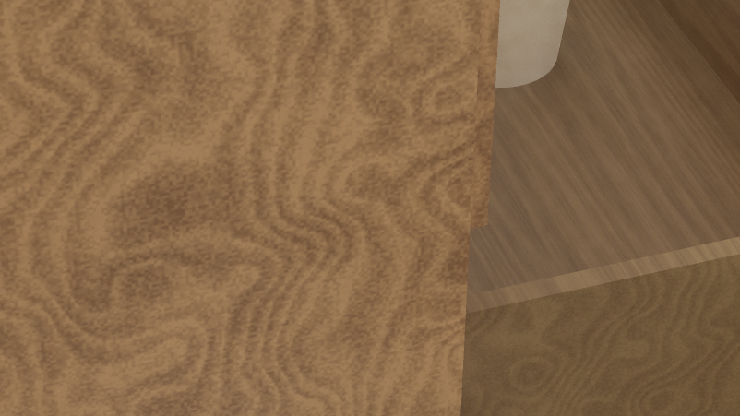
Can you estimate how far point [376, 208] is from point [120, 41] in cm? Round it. 10cm
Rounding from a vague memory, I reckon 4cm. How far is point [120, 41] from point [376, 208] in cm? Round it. 10cm
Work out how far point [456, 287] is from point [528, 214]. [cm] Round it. 23cm
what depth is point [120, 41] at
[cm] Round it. 53cm
